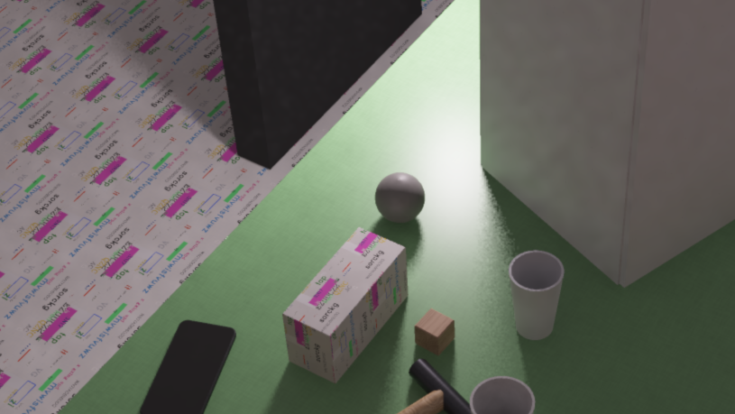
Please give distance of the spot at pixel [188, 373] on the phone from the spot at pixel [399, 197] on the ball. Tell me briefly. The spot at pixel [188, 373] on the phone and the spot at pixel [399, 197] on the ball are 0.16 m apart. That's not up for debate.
0.16 m
